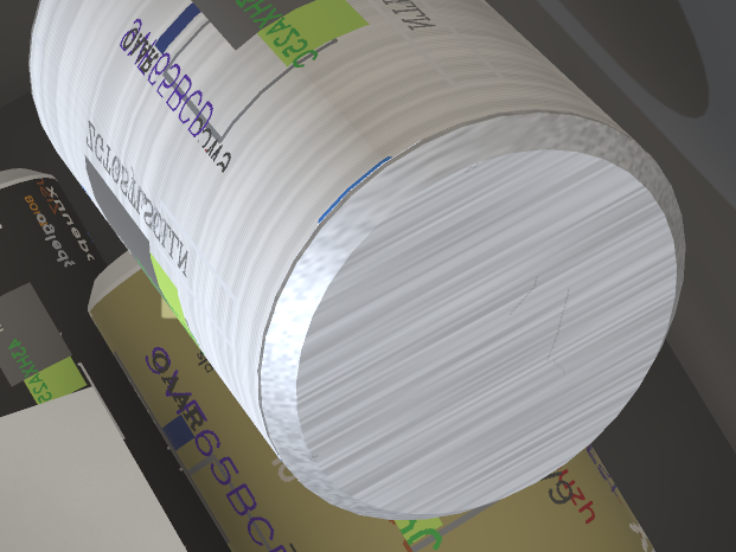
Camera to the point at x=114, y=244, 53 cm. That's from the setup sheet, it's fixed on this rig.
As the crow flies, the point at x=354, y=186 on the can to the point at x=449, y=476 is 4.9 cm.
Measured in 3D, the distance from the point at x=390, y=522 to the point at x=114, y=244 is 12.5 cm.
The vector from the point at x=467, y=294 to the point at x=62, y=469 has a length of 10.7 cm.
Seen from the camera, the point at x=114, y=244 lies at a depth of 53 cm.
